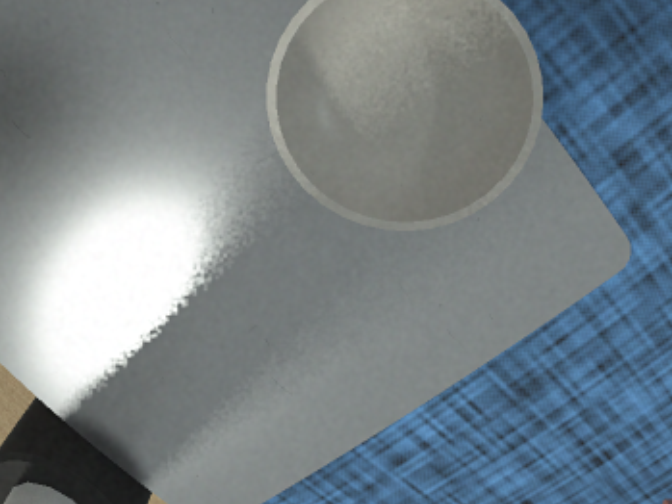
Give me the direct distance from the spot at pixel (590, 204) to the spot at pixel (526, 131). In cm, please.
5
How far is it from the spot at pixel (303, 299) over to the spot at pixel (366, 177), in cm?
5.9
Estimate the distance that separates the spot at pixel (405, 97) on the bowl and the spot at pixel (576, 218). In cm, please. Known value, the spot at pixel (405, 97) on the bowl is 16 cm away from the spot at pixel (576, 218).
16
